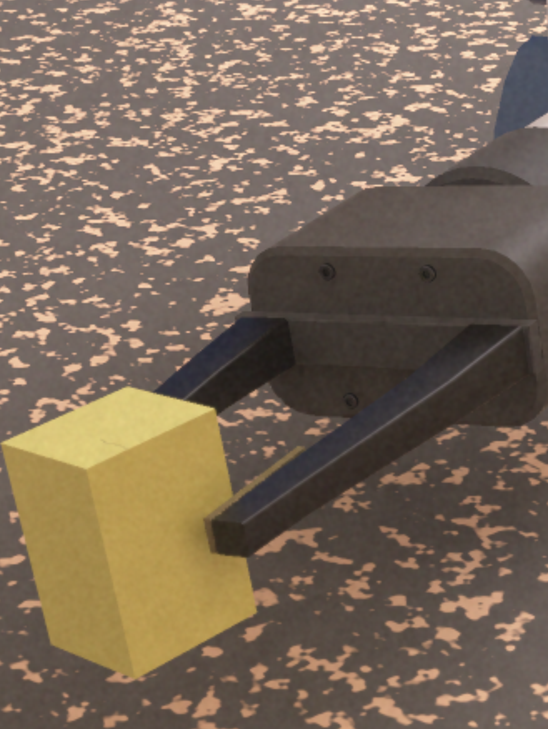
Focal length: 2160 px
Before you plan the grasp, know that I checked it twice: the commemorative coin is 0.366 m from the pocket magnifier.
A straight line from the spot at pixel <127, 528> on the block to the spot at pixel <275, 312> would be 0.156 m long.
